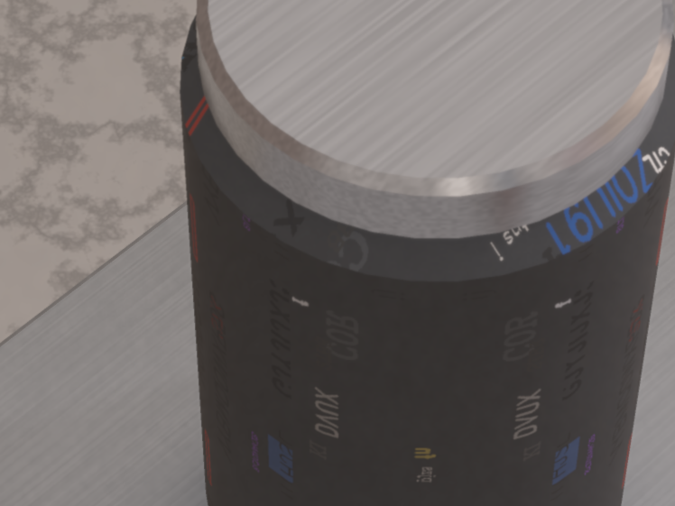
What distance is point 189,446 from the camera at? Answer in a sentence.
The scene depth at point 189,446 is 612 mm.
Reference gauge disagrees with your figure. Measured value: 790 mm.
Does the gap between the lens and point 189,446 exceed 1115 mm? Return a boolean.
False
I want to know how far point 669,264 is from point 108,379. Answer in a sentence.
Measured in 3D, the distance from point 669,264 to point 108,379 is 158 mm.
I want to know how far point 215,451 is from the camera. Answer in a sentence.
The distance from the camera to point 215,451 is 724 mm.
